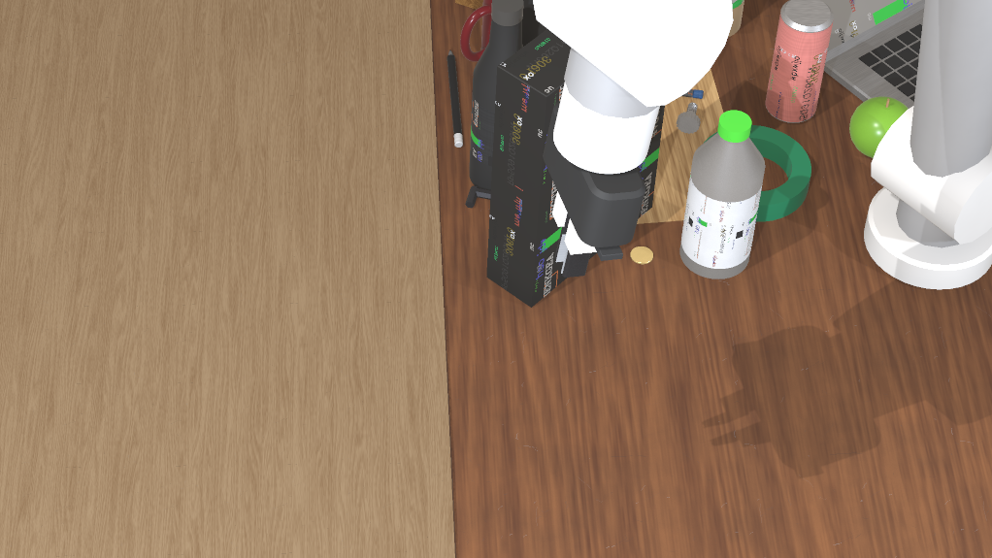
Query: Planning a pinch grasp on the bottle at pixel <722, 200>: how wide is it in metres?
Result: Approximately 0.07 m.
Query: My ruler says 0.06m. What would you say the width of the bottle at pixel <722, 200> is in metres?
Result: It's 0.06 m.
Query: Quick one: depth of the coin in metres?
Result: It's 1.99 m away.
